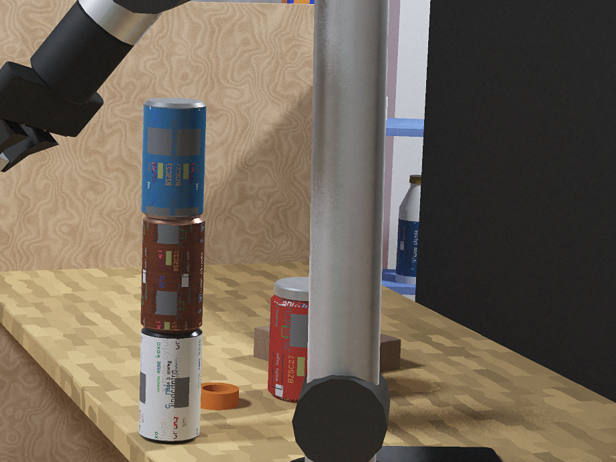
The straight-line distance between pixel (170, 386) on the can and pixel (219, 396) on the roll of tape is 16 cm.
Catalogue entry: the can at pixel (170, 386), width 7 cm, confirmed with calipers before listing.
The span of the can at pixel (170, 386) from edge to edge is 7 cm.
